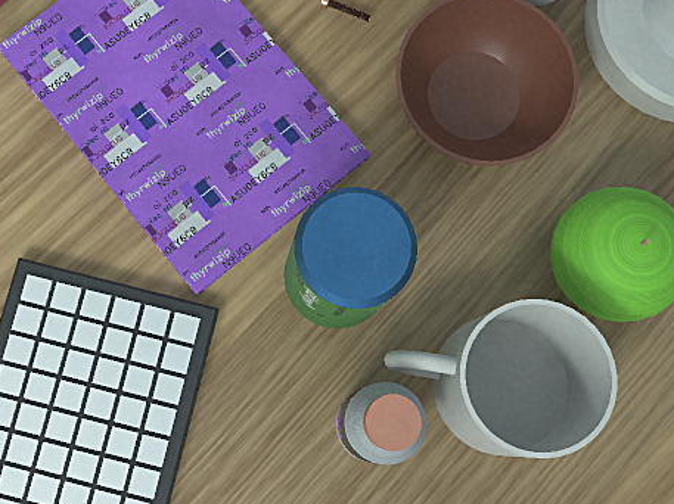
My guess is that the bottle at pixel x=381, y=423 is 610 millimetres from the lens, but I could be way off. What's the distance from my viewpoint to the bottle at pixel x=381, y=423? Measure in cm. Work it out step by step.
Physical size ≈ 4.3 cm
Endpoints: (380, 383), (380, 463)
Size in pixels = 463 − 383 = 80 px
Focal length ≈ 1140 px
Distance from the camera = focal length × physical size ÷ size in pixels = 1140 × 4.3 ÷ 80 = 61.3 cm
